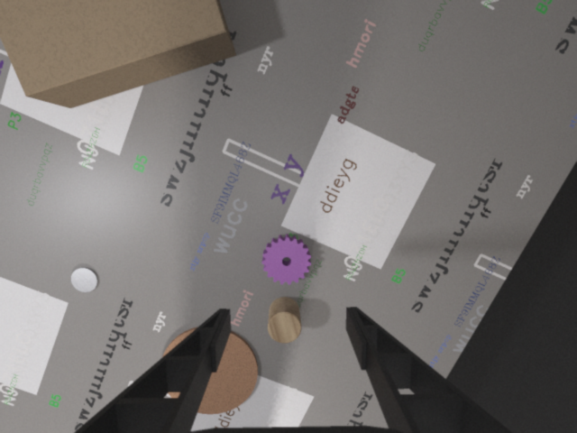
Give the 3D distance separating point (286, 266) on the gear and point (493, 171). Around 20.4 centimetres.
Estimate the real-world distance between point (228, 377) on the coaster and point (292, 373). roughly 6.3 centimetres
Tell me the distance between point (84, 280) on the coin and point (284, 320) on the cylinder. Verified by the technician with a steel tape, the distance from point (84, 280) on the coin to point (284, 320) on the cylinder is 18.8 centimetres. Straight line: 18.8 centimetres.
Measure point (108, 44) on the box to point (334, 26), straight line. Straight line: 16.8 centimetres.
